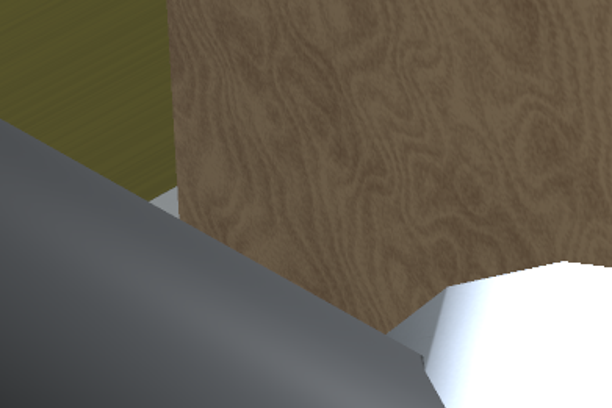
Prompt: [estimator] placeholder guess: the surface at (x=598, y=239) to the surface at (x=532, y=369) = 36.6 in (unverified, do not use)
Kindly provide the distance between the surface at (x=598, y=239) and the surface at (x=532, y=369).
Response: Looks like 8.3 in.

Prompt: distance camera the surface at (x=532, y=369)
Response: Roughly 18.6 in.

